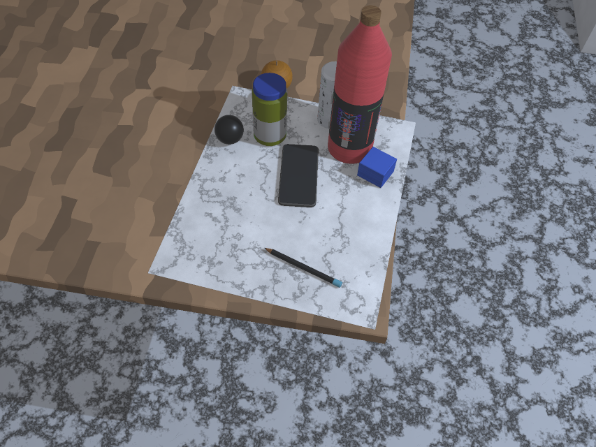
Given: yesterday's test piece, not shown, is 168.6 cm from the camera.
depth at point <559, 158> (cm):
200.4
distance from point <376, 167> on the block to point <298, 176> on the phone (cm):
14.5
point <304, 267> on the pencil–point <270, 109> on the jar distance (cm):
29.6
